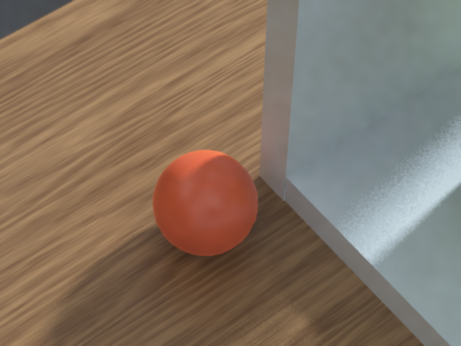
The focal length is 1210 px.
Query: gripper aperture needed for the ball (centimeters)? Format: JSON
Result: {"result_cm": 3.9}
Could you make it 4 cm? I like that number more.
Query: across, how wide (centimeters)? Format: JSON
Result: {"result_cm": 3.9}
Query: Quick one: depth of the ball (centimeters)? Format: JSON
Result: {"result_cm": 43.6}
